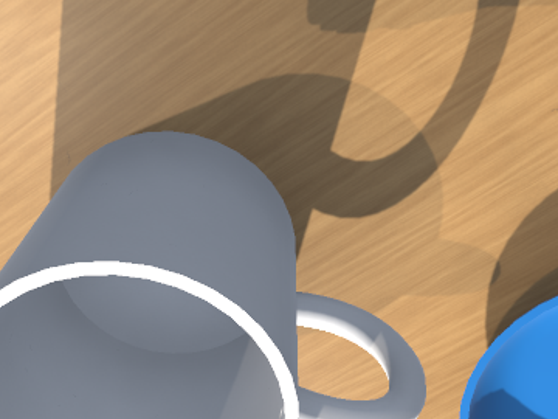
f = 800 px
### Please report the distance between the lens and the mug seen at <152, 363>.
About 256mm

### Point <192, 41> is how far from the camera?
About 228mm

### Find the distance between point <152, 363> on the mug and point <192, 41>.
About 101mm

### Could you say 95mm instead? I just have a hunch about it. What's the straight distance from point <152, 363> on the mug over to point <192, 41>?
About 101mm

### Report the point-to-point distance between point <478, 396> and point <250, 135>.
About 112mm

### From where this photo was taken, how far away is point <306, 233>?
About 250mm

